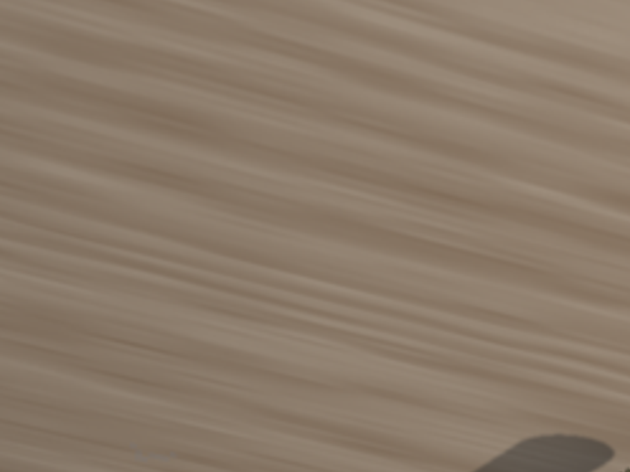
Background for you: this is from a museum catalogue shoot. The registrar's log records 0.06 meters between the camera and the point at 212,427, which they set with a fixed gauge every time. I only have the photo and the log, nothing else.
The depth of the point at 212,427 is 0.06 meters.
